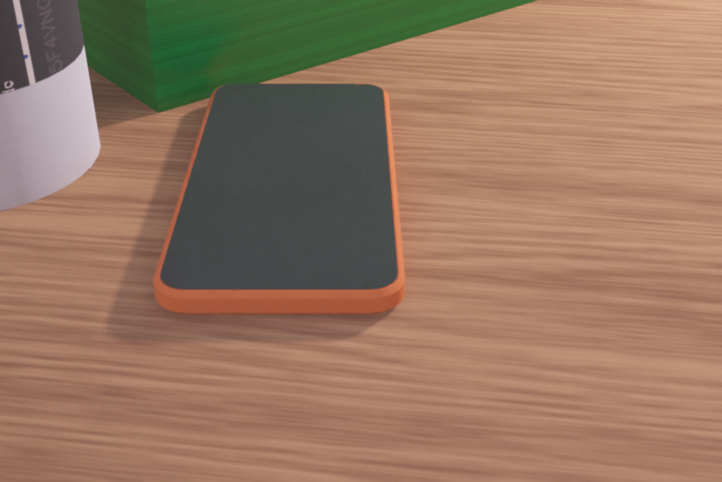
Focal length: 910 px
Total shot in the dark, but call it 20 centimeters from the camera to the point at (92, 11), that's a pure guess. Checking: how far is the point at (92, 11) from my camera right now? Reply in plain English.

38.7 centimeters from the camera.

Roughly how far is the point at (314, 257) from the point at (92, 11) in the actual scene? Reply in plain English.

I get 18.6 centimeters.

